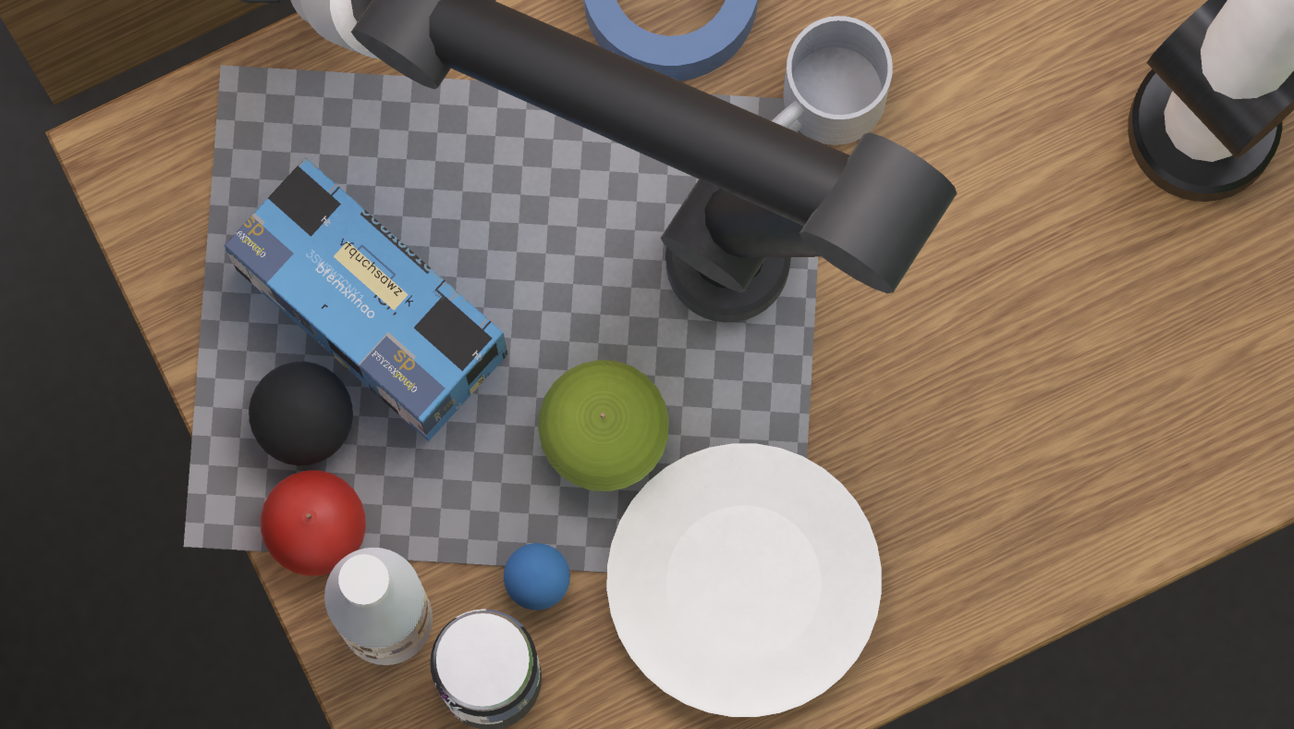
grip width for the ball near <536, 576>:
0.04 m.
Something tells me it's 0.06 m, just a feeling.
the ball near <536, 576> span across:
0.04 m.
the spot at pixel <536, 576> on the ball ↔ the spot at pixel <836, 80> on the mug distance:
0.38 m.
